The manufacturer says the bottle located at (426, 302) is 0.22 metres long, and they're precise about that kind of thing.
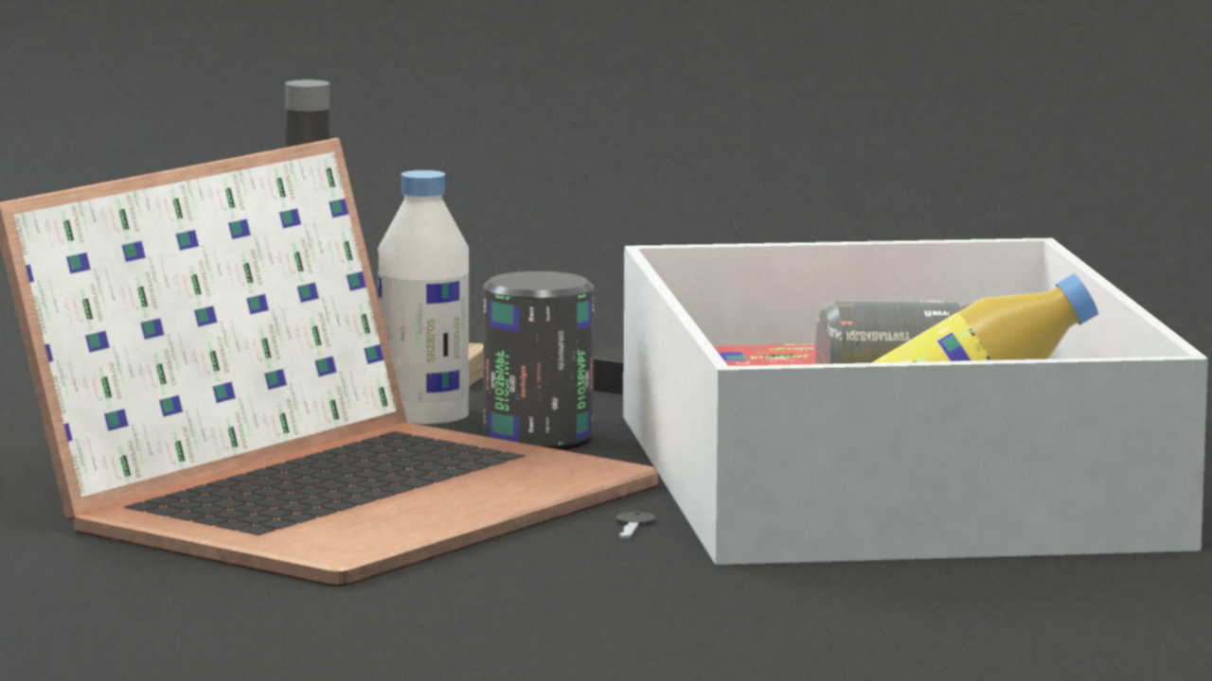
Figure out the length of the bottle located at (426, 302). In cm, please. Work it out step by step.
Real span = 22.0 cm (your figure)
So the length is 22.0 cm.
